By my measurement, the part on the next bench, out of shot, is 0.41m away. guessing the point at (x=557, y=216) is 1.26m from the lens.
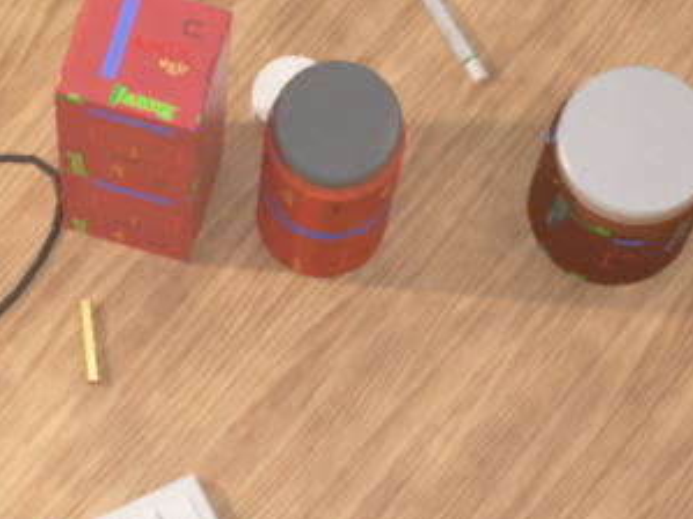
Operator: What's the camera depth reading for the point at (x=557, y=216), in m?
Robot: Around 1.62 metres.
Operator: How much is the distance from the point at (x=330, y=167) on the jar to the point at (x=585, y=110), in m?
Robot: They're about 0.14 metres apart.
